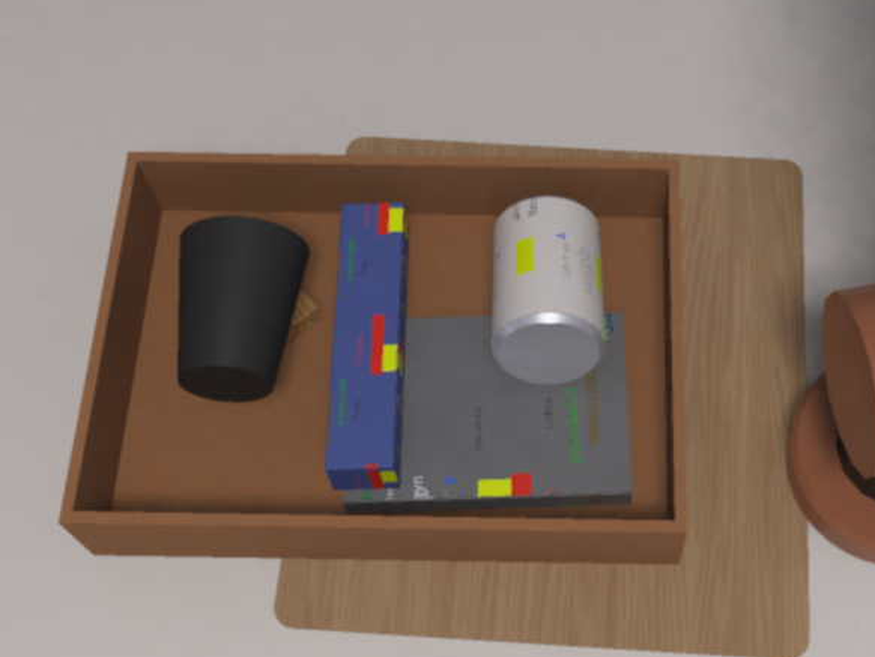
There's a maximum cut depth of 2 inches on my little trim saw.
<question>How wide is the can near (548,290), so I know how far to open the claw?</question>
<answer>3 inches wide.</answer>
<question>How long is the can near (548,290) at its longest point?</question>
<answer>close to 5 inches</answer>
